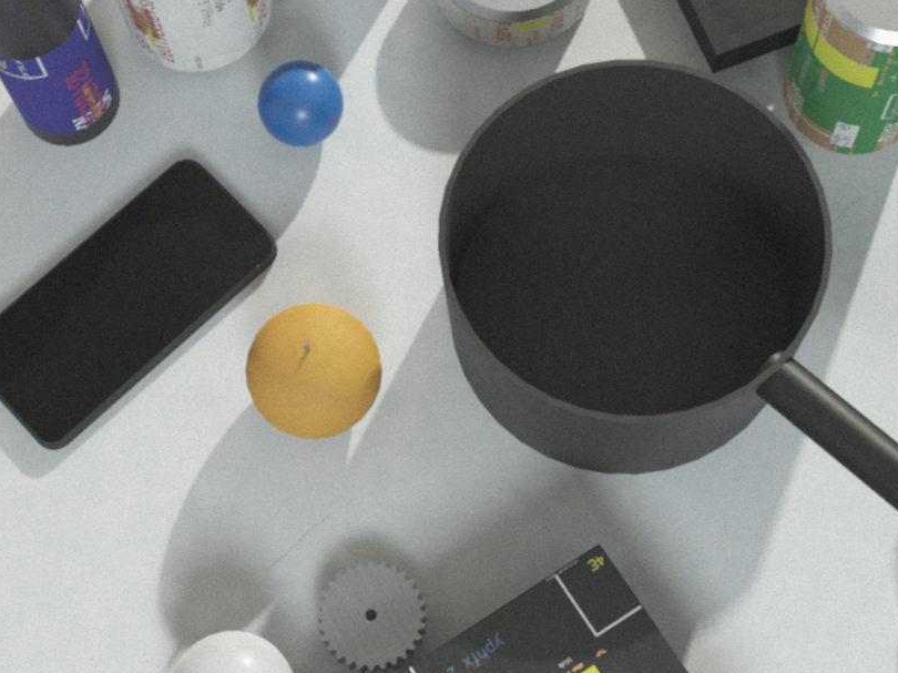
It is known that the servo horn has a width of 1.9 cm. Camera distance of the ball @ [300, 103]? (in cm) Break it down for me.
Actual size ~ 4.2 cm
Edge pixels: (270, 73), (331, 134)
Apparent size = sqrt((331 - 270)**2 + (134 - 73)**2) = 86 px
Focal length ~ 1850 px
Depth = focal length * actual size / apparent size = 1850 * 4.2 / 86 = 90.3 cm
